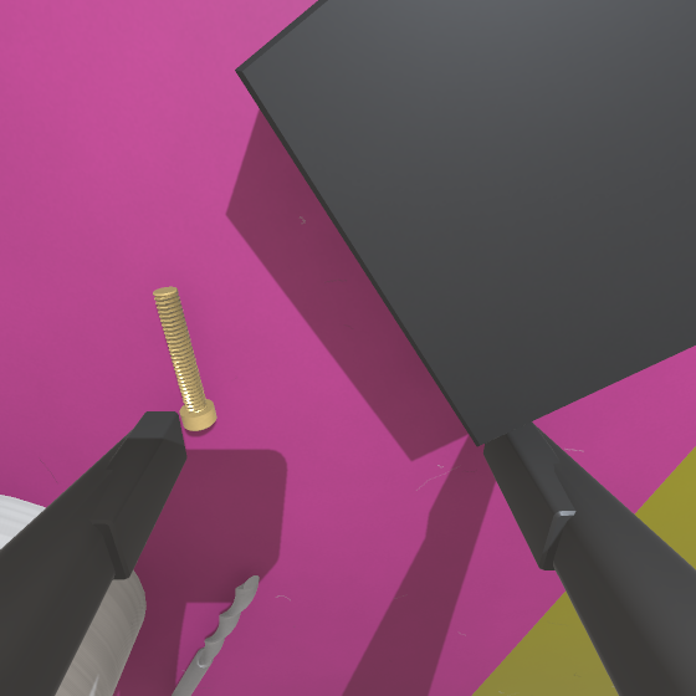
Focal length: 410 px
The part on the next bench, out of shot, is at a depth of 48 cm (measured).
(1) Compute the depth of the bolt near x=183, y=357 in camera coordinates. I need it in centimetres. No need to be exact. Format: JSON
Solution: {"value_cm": 9}
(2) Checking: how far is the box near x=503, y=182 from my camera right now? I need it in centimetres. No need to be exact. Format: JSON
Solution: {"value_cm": 6}
